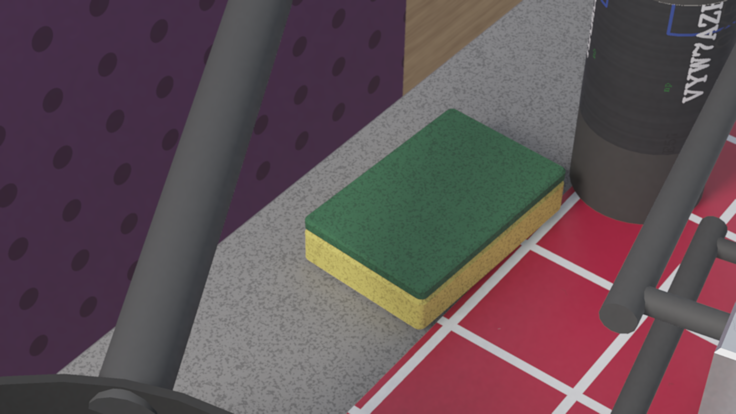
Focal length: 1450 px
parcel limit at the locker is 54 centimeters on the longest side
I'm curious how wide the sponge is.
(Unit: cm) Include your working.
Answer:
Depth ≈ 60.8 cm
Edge pixels: (385, 156), (487, 272)
Apparent span = √((487 − 385)² + (272 − 156)²) = 154 px
Actual span = depth × apparent span ÷ focal length = 60.8 × 154 ÷ 1450 = 6.5 cm
